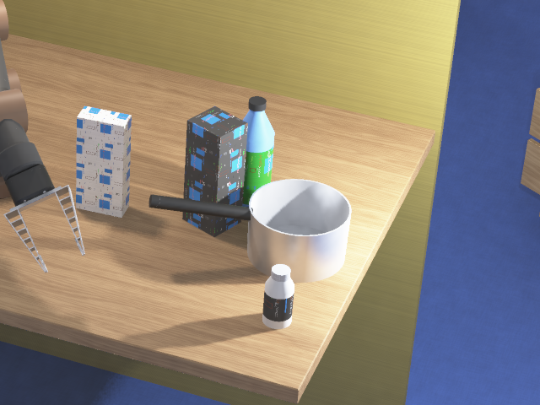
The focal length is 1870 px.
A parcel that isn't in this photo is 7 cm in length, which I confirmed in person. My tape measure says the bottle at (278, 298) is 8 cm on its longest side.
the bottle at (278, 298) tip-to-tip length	8 cm
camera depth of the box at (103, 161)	236 cm
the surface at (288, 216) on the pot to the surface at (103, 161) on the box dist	25 cm
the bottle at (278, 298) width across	3 cm
